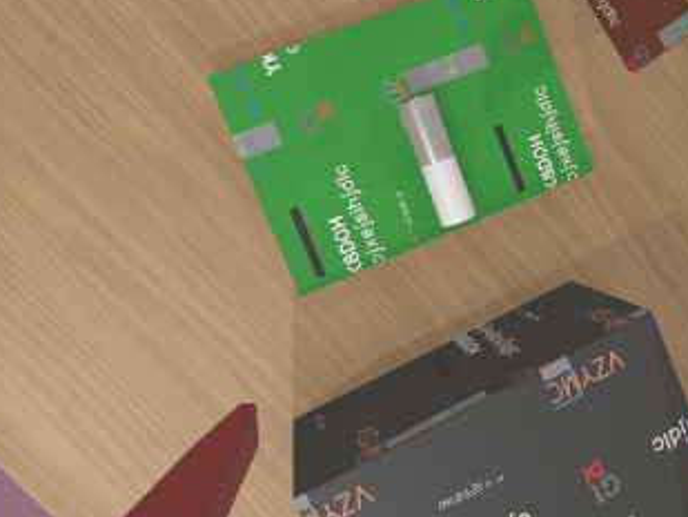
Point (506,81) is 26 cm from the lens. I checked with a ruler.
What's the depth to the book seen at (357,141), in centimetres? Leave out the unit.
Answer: 25.9
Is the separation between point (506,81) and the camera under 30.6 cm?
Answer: Yep
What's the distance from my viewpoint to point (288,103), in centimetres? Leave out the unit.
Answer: 25.5
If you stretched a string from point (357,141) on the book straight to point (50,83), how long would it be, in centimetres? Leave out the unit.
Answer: 11.8
